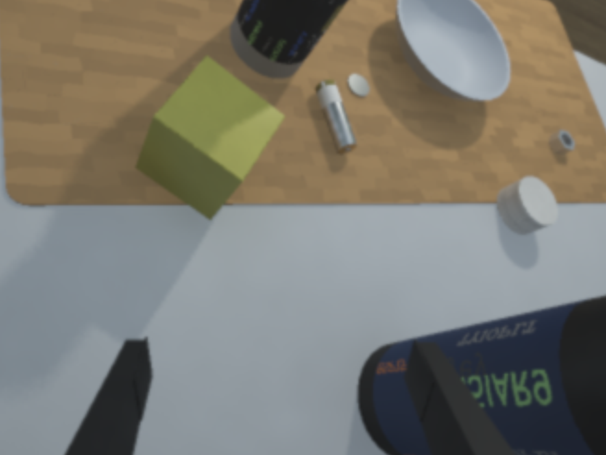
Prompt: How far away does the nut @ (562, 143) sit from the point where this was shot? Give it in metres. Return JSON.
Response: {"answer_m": 0.452}

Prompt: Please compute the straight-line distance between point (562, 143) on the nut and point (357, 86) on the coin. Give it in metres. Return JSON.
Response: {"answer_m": 0.219}

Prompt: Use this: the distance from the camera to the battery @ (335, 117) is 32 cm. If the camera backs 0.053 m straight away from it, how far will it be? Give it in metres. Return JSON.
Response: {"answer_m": 0.373}

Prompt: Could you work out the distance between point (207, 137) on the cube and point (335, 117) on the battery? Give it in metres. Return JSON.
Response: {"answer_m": 0.126}

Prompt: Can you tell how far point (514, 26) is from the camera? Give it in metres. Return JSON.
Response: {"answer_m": 0.512}

